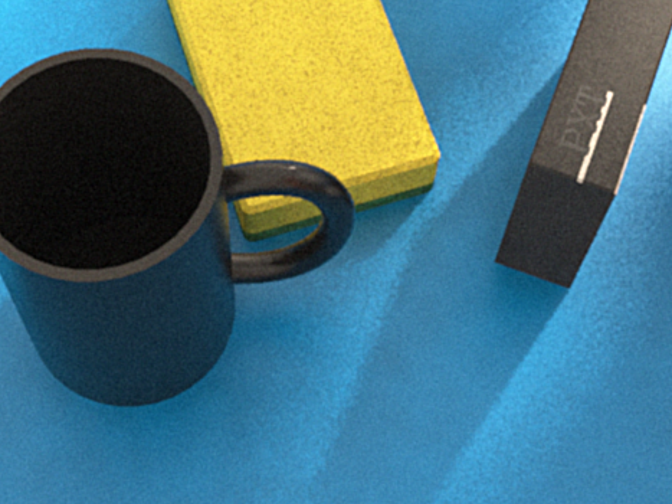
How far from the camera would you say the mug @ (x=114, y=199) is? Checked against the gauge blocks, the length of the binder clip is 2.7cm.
approximately 47cm
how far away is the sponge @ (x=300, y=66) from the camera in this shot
approximately 48cm
